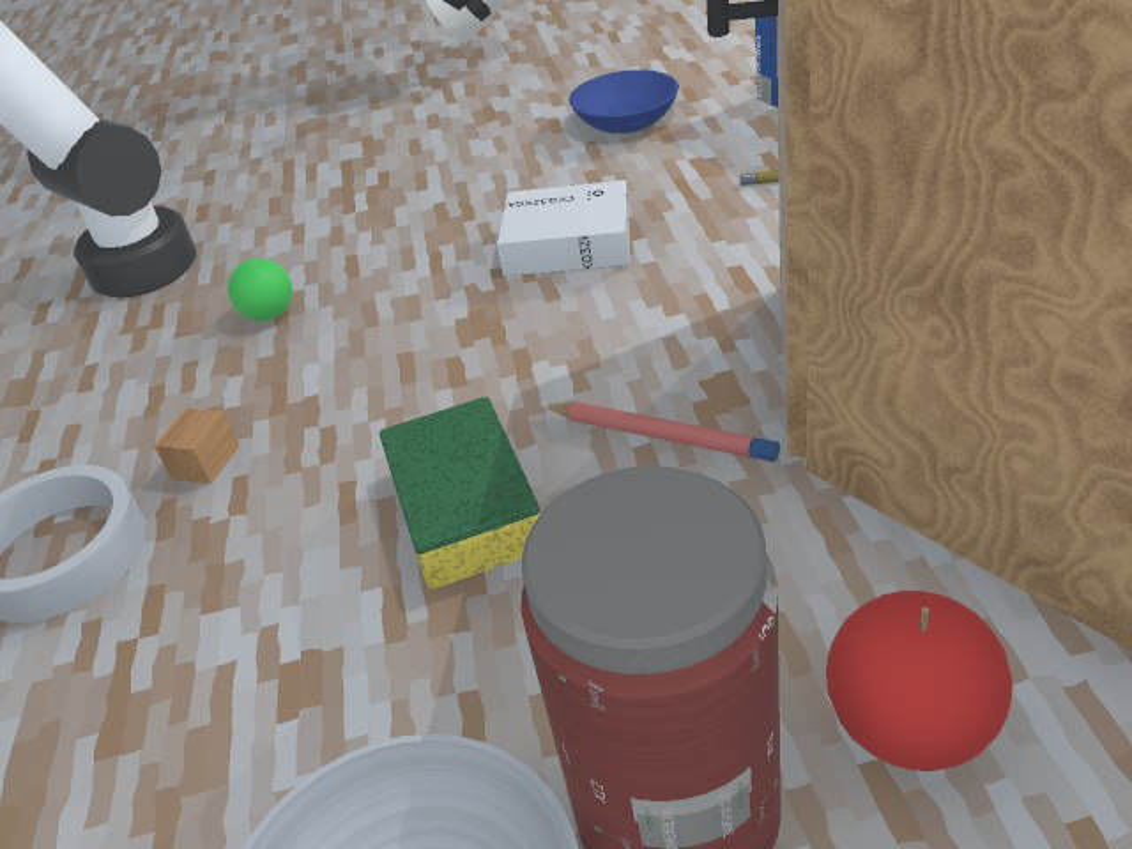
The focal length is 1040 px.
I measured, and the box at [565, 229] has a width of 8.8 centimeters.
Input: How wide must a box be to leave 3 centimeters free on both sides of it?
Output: 14.8 centimeters.
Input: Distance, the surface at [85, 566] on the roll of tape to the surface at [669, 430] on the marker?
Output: 30.9 centimeters.
